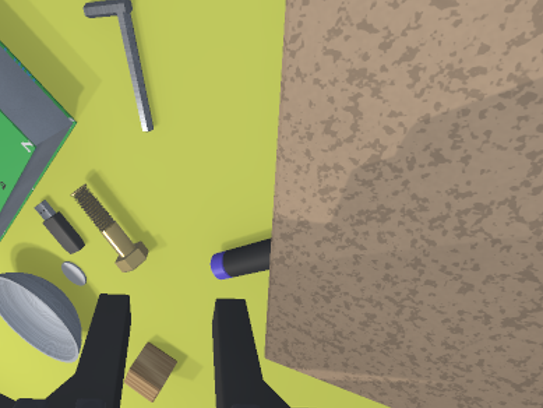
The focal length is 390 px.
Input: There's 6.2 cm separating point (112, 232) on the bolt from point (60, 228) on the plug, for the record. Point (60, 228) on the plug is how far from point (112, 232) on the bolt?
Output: I get 6.2 cm.
